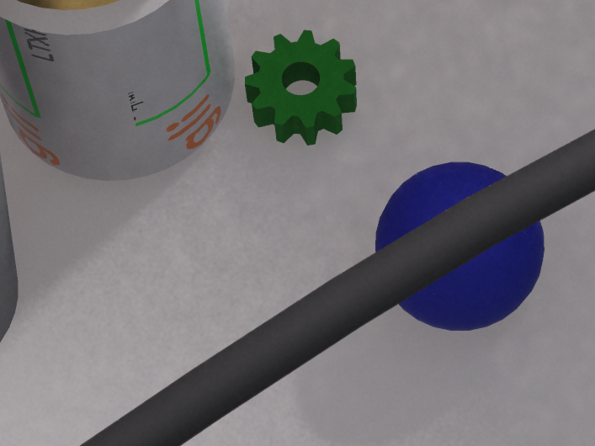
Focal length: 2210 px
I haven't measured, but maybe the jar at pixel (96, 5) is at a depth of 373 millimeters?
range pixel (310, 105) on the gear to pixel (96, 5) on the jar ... 93 millimeters
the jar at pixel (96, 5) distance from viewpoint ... 514 millimeters
